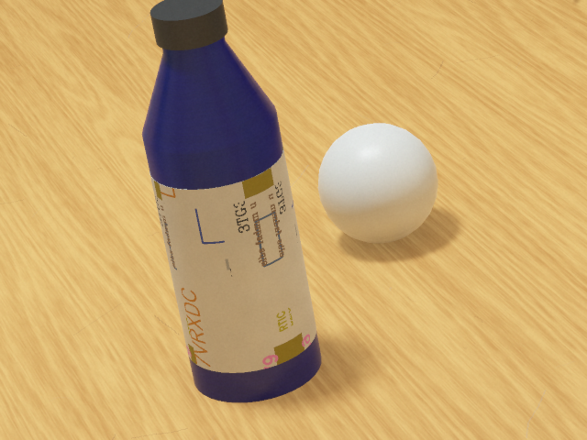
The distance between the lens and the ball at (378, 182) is 1.086 metres.
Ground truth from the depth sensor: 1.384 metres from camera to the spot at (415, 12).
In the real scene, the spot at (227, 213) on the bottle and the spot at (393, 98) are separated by 0.325 metres, point to point.
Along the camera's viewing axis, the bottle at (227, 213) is 0.967 metres out.
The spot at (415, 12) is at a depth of 1.384 metres.
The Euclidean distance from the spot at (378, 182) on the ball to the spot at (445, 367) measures 0.116 metres.
